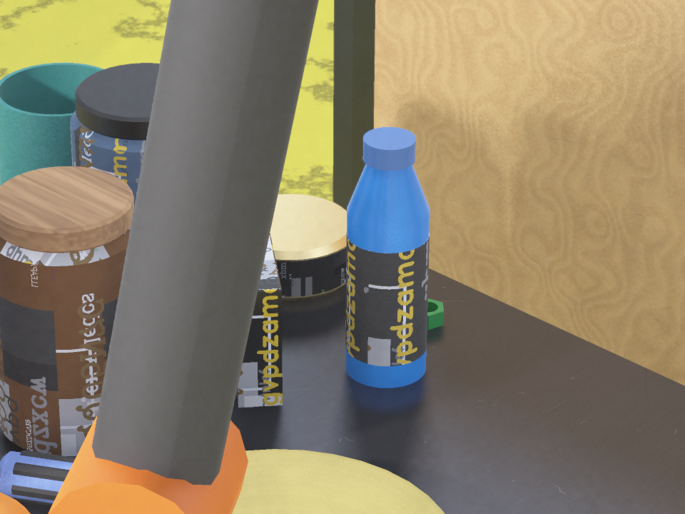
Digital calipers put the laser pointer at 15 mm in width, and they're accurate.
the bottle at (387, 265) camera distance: 1437 mm.
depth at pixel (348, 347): 1480 mm.
